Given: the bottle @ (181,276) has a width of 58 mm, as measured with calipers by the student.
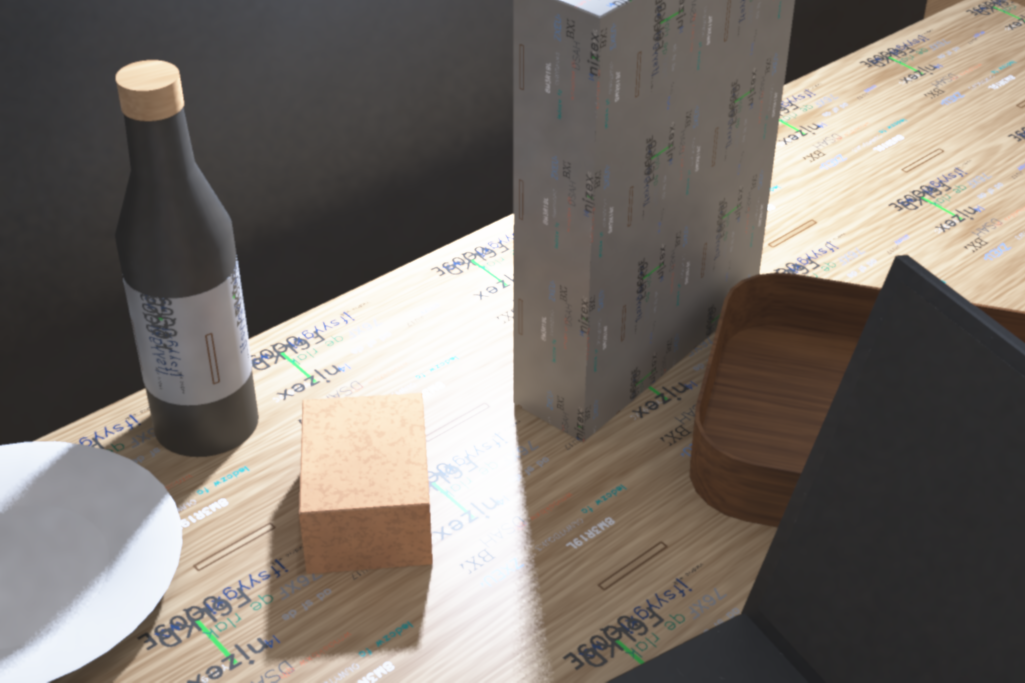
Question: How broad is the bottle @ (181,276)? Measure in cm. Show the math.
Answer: True size ≈ 5.8 cm, as given
Answer: 5.8 cm
